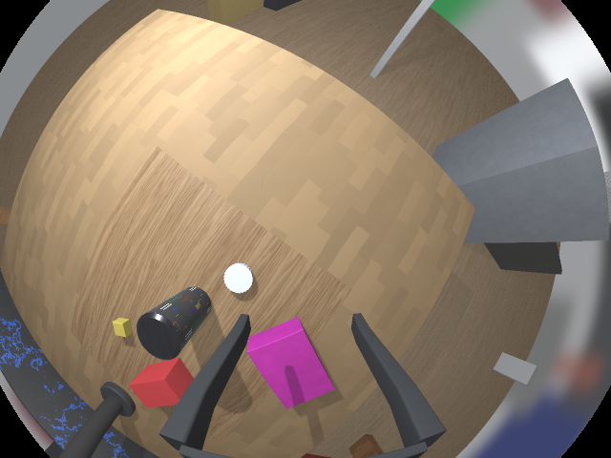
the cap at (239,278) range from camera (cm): 28.1
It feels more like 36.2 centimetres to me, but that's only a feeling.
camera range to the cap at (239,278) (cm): 28.1
